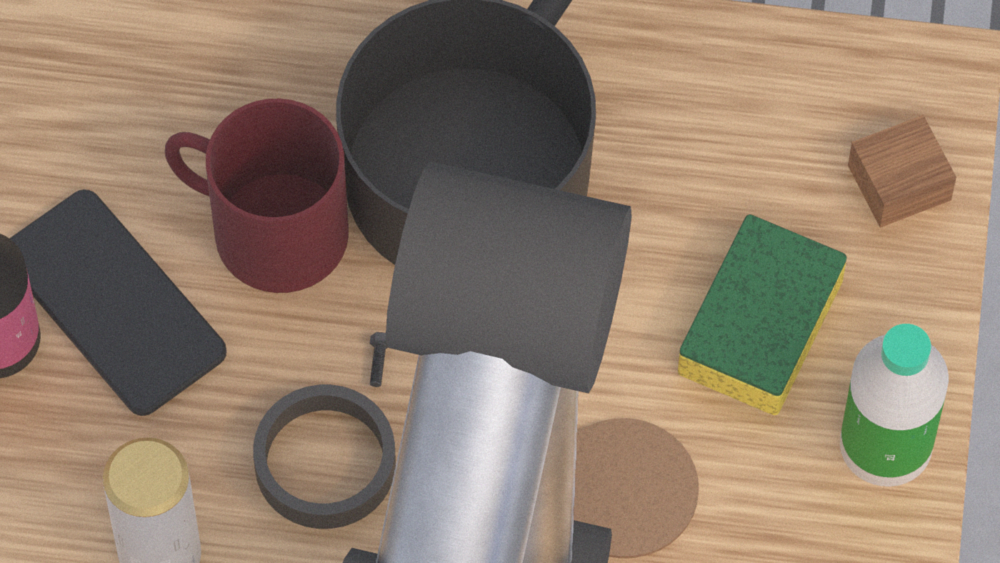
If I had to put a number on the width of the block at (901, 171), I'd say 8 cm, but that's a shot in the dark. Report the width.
6 cm

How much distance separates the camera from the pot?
289 cm

